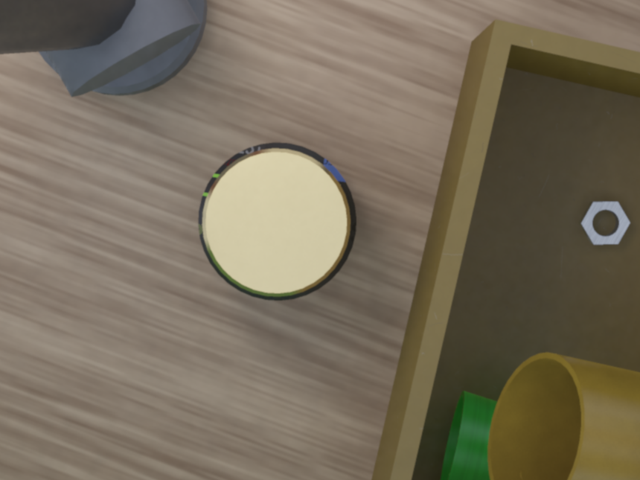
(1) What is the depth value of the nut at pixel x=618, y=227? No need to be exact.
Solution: It's about 112 centimetres away.
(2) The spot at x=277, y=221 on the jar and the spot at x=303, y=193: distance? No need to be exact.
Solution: approx 2 centimetres
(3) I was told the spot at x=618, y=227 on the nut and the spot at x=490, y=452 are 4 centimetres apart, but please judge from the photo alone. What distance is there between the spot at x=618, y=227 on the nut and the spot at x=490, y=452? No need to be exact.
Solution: 20 centimetres
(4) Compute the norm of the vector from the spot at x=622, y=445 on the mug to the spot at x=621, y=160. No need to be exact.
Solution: 25 centimetres
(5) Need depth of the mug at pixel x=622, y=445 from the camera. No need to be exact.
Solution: I'd estimate 93 centimetres.
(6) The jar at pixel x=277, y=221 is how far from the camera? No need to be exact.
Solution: 102 centimetres.
